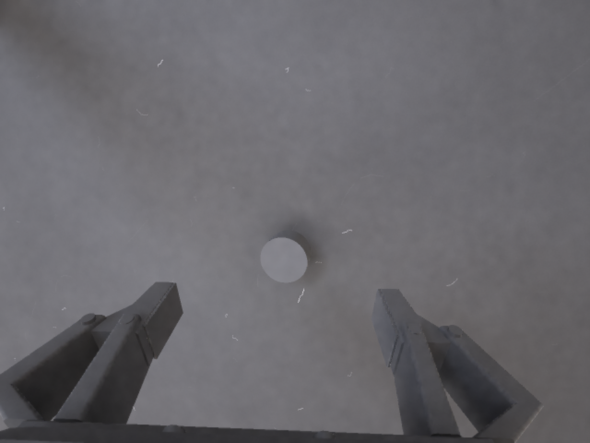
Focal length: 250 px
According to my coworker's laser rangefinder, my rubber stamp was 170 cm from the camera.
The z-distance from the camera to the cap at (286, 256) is 17.8 cm.
